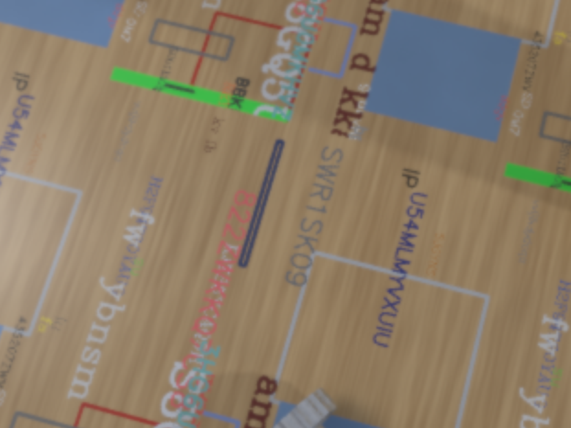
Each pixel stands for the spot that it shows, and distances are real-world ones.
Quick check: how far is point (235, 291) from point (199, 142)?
About 6.3 centimetres
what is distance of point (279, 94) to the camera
About 31.7 centimetres
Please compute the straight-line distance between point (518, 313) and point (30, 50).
About 22.5 centimetres
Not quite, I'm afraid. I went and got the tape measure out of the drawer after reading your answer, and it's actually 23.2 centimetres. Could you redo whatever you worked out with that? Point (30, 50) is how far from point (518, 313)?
23.2 centimetres
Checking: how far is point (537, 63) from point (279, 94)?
About 10.9 centimetres
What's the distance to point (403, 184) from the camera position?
About 31 centimetres
